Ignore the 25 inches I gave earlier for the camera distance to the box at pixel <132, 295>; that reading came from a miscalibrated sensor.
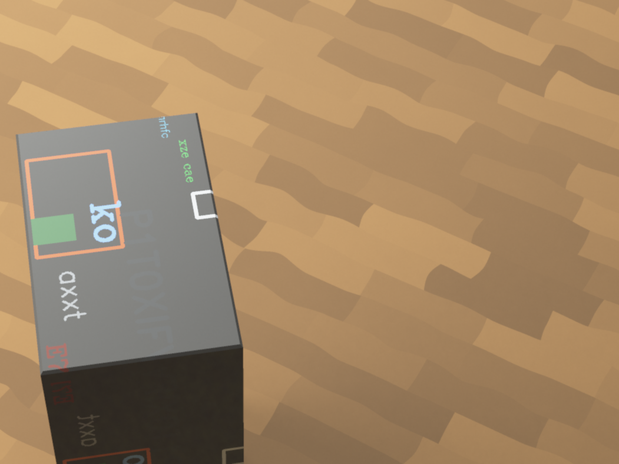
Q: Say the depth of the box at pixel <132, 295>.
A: 19 inches.
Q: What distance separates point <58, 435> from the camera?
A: 19 inches.
